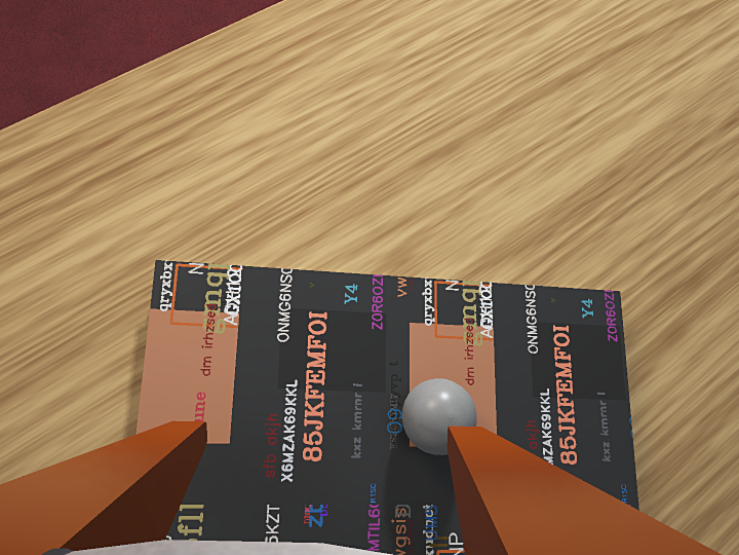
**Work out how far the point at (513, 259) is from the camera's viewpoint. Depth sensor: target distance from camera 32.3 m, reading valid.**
It looks closer to 32.3 cm, so I'd double-check that 32.3 m.

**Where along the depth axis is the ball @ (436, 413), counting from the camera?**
Approximately 24.5 cm.

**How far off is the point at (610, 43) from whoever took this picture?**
The point at (610, 43) sits about 37 cm away.

